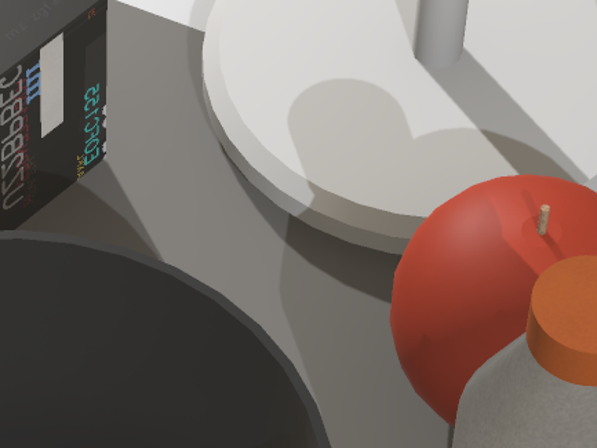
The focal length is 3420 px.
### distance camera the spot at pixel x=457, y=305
95.4 centimetres

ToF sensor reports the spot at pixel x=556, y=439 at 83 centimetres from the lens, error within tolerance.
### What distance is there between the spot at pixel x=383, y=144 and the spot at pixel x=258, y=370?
15.6 centimetres

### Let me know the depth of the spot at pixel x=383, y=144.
104.1 centimetres

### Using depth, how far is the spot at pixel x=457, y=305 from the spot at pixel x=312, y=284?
9 centimetres

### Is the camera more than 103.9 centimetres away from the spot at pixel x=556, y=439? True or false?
False

